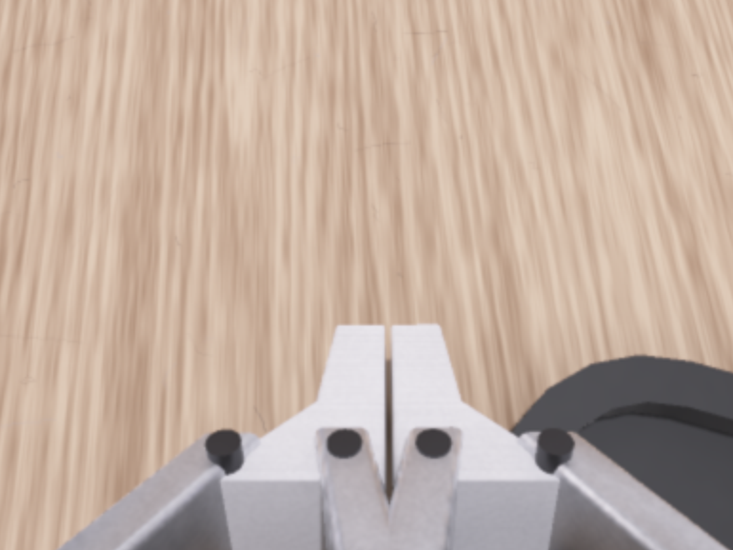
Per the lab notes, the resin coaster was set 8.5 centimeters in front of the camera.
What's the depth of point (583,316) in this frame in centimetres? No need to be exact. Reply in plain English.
Relative to the camera, point (583,316) sits at a depth of 14 centimeters.
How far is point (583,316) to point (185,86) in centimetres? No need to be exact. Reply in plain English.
The segment joining point (583,316) and point (185,86) has a length of 9 centimeters.
